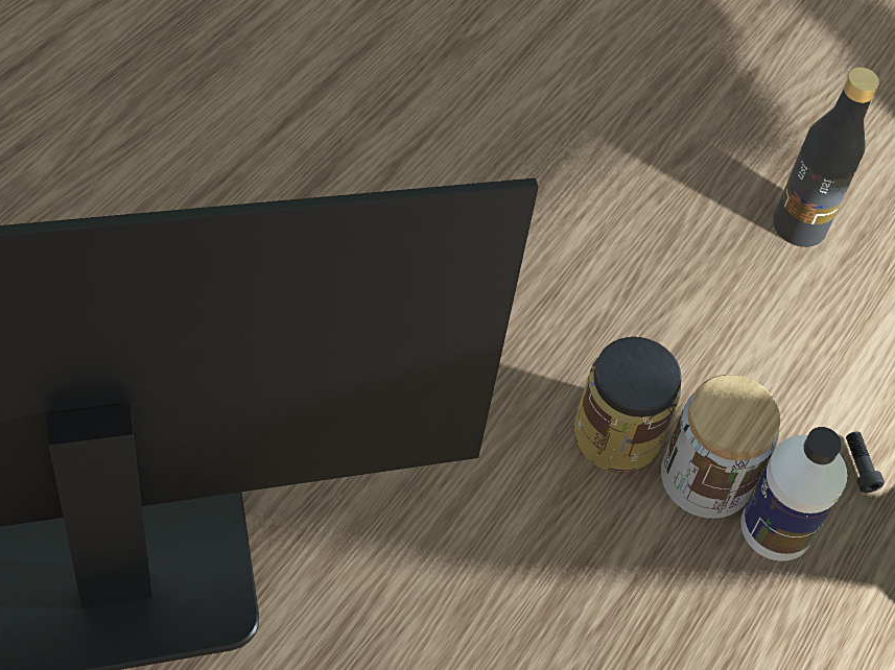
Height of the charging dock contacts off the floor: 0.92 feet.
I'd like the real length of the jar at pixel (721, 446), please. 0.5 feet.
